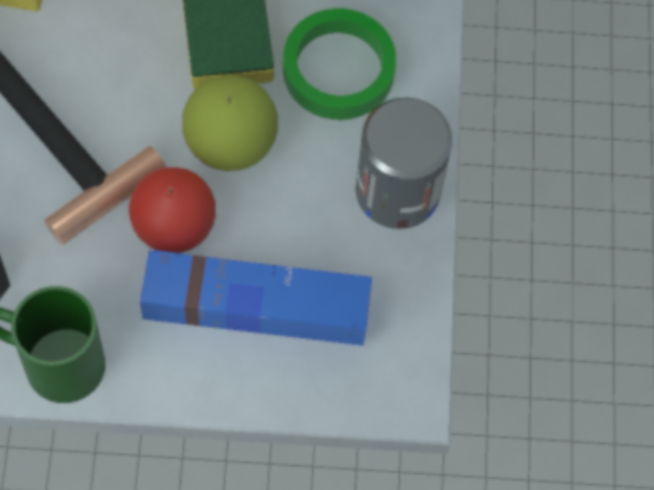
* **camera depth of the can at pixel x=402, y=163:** 1.42m
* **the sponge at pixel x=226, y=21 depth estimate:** 1.56m
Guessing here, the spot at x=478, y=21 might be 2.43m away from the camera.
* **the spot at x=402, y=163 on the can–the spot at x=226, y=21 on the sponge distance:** 0.24m
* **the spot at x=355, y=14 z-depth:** 1.58m
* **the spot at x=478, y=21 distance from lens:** 2.57m
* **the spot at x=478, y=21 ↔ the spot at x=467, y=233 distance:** 0.34m
